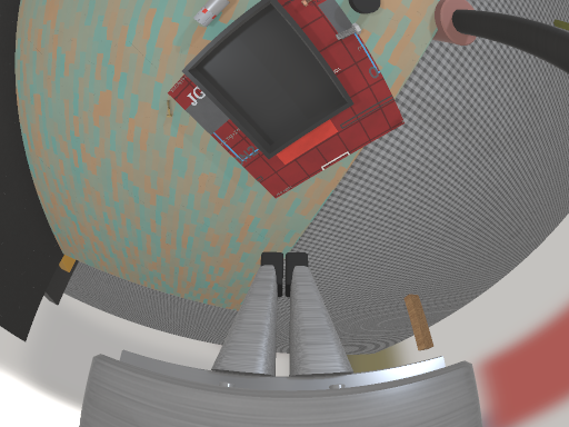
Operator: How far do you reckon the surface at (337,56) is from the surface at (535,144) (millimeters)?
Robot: About 2154 mm apart.
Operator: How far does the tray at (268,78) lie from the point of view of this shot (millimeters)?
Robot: It's roughly 320 mm from the lens.
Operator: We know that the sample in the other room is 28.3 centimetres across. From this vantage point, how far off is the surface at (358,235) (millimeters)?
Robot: Around 1715 mm.
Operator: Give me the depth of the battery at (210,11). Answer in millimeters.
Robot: I'd say 225 mm.
